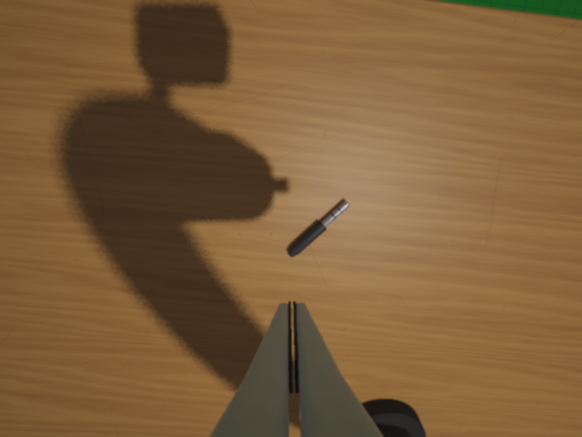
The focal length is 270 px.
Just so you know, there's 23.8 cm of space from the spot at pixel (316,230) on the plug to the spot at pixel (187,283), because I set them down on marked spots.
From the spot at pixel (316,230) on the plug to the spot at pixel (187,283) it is 23.8 cm.
